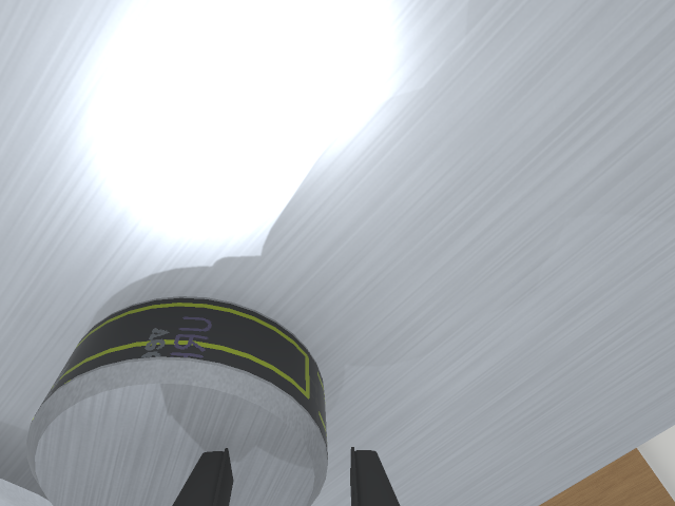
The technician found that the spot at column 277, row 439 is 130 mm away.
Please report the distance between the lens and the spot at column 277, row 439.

130 mm from the camera.

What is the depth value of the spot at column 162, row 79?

115 mm from the camera.

